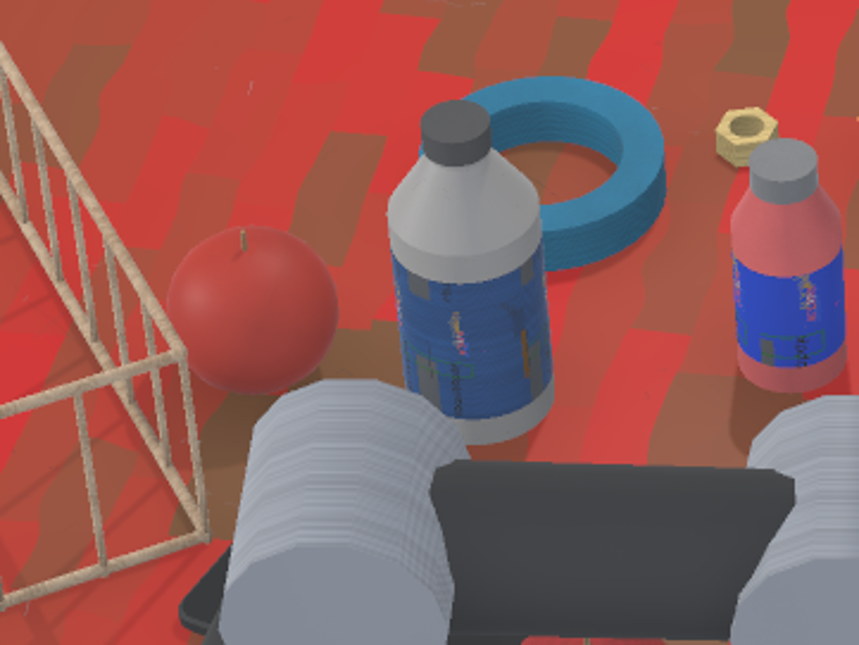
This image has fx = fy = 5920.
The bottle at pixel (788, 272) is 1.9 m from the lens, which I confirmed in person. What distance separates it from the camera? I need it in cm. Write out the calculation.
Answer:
Distance from the camera: about 190.0 cm, as given
So the depth is 190.0 cm.
